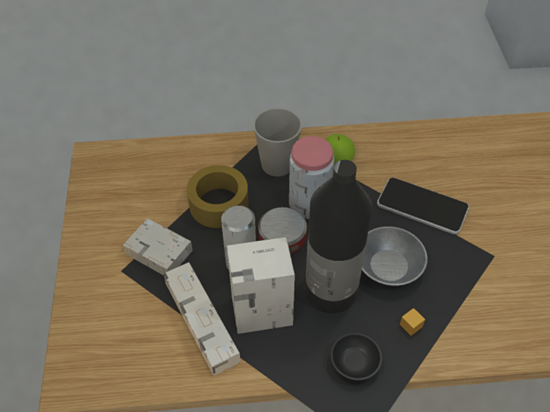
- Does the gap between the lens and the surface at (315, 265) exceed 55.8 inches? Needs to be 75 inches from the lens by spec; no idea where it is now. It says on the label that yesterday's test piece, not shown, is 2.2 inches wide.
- No.
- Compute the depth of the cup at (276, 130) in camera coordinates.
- 51.1 inches.
